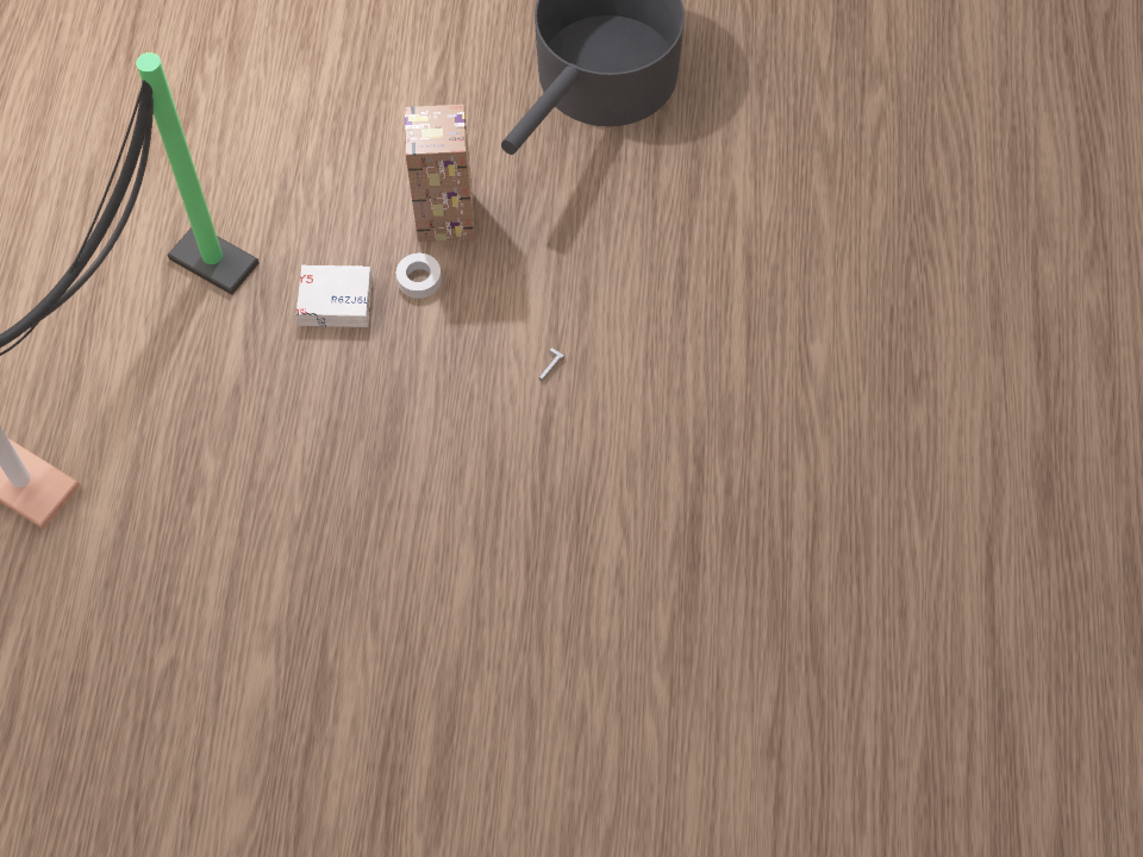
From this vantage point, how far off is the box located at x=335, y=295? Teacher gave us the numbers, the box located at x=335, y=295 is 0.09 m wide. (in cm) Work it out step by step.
Real span ≈ 9.0 cm (your figure)
Edge pixels: (299, 295), (371, 297)
Span in pixels = sqrt((371 - 299)^2 + (297 - 295)^2) = 72 px
Focal length ≈ 1810 px
Depth = focal length * real span / span in pixels = 1810 * 9.0 / 72 = 226.2 cm
